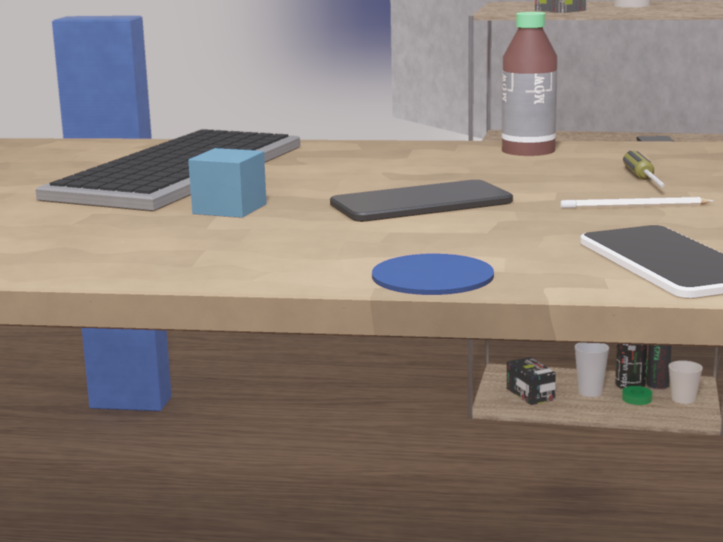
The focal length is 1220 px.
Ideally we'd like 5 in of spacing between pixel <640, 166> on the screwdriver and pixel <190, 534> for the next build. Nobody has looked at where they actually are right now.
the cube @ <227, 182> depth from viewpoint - 42 in.
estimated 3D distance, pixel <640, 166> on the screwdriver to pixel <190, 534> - 56 in.
